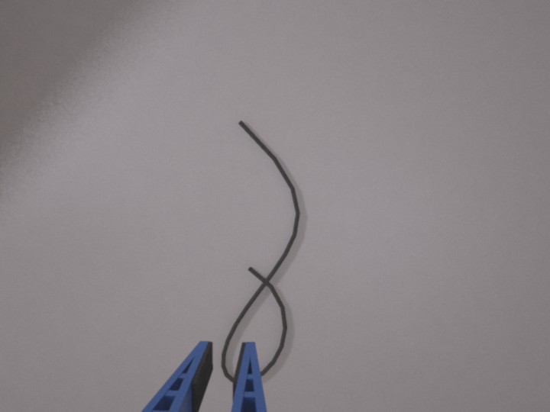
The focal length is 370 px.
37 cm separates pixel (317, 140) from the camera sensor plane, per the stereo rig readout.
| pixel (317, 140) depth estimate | 37 cm |
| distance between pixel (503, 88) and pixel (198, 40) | 30.4 cm |
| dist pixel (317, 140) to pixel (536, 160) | 21.8 cm |
